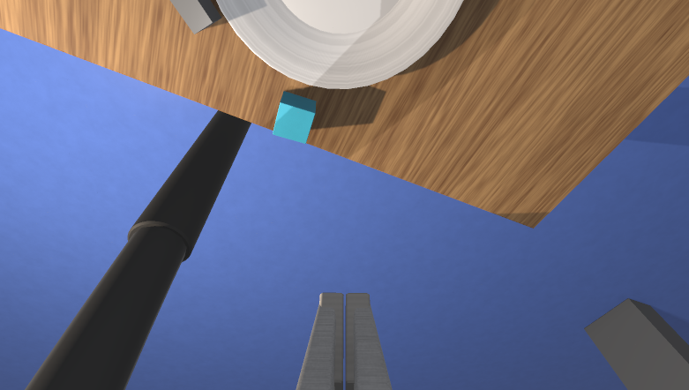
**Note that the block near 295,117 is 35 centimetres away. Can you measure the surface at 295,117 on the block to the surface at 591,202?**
I get 174.8 centimetres.

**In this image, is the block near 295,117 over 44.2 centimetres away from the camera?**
no

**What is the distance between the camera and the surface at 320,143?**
That's 41.2 centimetres.

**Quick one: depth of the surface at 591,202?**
157.1 centimetres.

